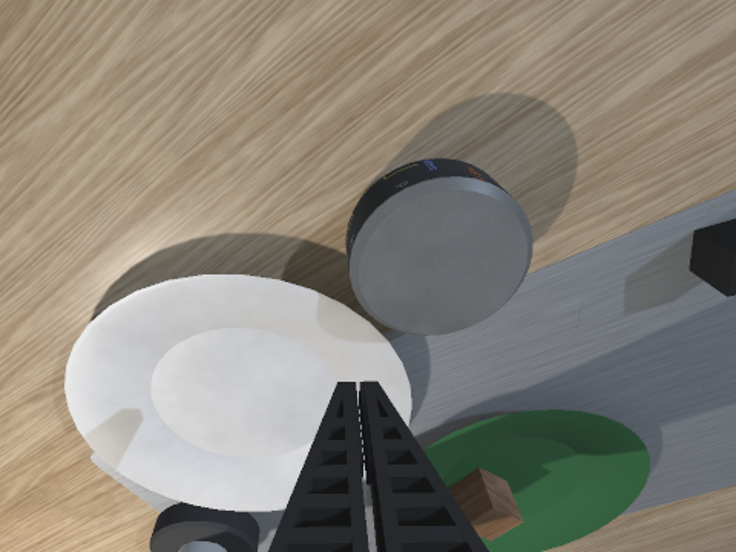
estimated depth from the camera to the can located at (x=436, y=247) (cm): 19.6
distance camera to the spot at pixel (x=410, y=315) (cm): 21.4
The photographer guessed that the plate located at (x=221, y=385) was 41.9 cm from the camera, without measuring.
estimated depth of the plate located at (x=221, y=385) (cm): 26.8
